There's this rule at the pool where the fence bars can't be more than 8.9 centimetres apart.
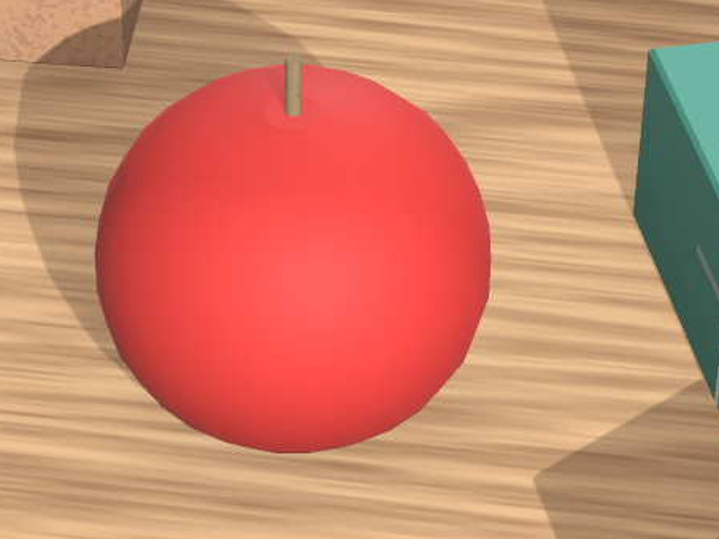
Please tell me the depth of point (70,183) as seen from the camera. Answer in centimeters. 54 centimetres.
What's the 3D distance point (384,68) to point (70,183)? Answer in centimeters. 6.8 centimetres.
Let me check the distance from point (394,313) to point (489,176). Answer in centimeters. 9.7 centimetres.
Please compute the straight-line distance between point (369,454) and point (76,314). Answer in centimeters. 6.1 centimetres.
